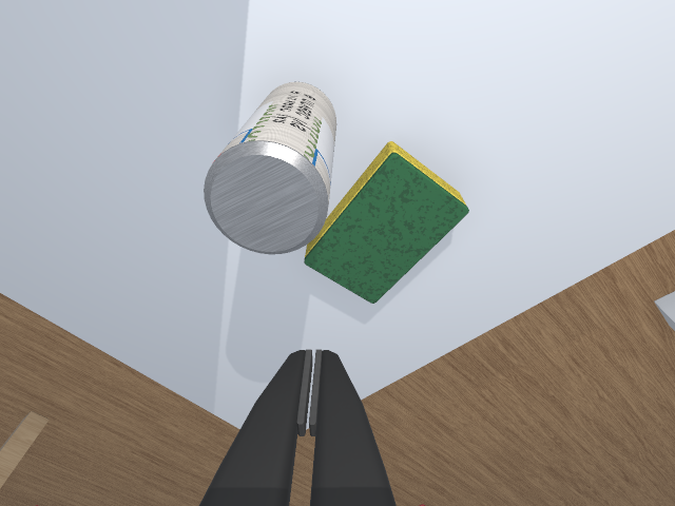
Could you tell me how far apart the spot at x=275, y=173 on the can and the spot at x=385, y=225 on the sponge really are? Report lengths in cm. Approx. 14.3 centimetres
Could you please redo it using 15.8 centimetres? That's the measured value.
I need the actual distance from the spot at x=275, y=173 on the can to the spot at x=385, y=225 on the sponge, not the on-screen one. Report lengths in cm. 15.8 centimetres
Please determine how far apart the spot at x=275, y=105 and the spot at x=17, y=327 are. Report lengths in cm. Approx. 186.2 centimetres
